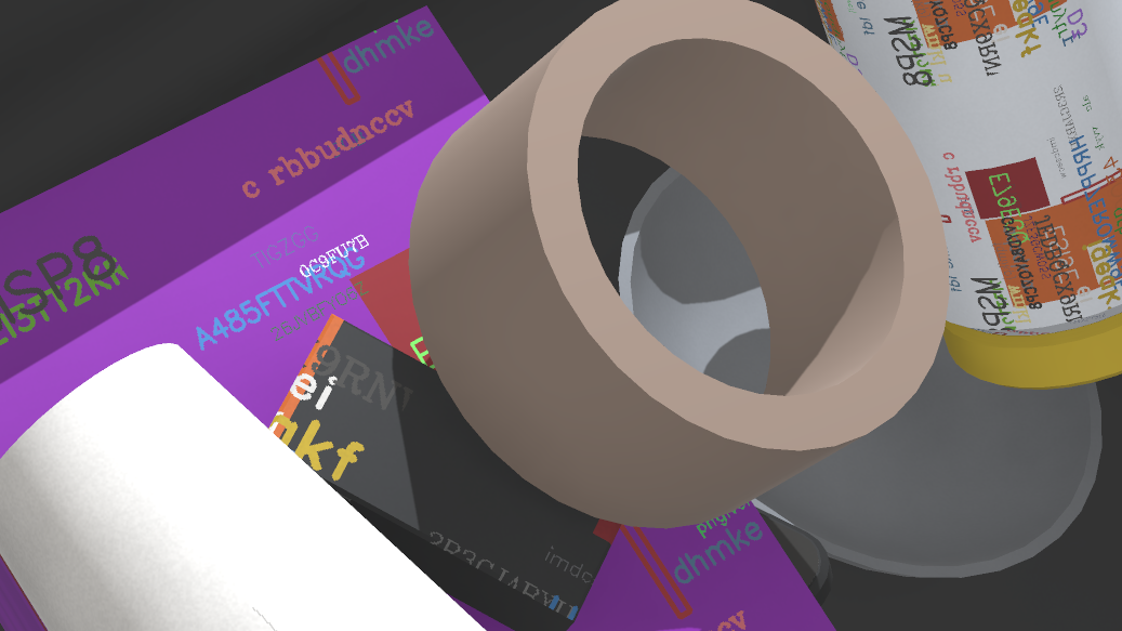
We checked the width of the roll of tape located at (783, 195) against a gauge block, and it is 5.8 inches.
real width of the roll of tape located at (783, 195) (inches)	5.8
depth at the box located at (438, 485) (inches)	35.3
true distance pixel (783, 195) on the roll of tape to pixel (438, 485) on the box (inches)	5.3
